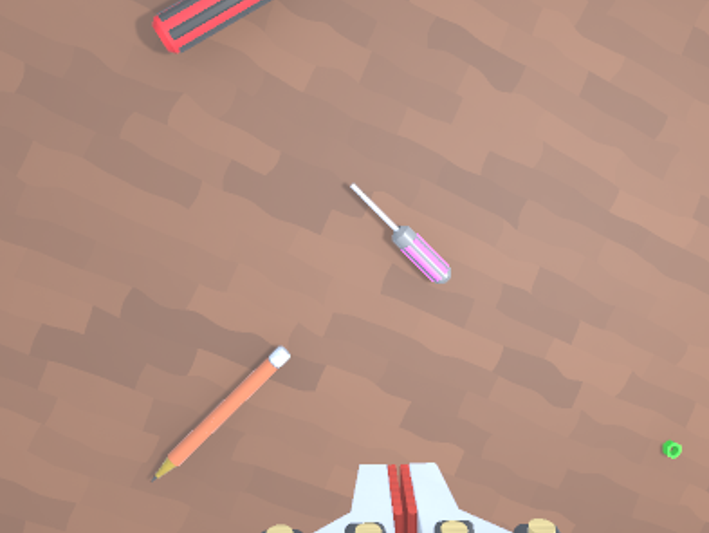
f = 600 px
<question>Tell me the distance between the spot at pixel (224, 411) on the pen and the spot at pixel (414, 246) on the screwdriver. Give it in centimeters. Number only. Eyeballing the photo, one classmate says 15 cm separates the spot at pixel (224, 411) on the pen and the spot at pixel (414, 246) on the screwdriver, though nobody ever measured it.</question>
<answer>14</answer>
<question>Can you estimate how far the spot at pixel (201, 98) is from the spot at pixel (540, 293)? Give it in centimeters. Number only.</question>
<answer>22.9</answer>
